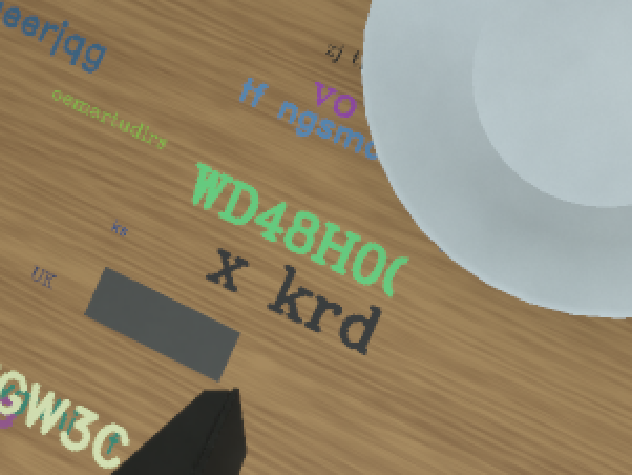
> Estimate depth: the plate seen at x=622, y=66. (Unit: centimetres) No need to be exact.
Approximately 23cm.
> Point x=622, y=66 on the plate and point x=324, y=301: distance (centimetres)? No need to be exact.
Approximately 14cm.
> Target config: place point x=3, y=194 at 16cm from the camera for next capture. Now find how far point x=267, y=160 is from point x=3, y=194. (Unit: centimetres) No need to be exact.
Approximately 11cm.
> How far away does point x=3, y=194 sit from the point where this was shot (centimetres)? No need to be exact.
Approximately 31cm.
